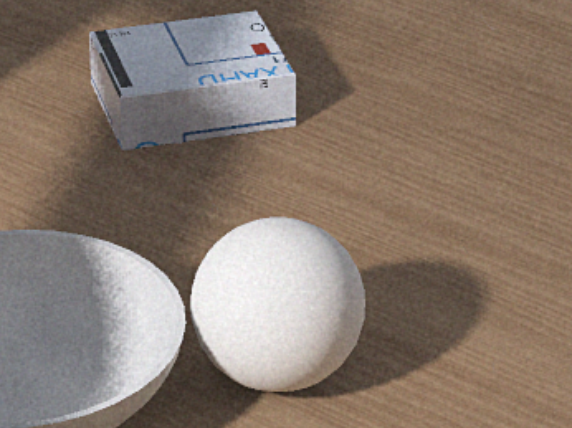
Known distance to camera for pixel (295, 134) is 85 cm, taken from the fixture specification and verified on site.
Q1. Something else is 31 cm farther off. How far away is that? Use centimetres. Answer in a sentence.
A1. It works out to 116 cm.

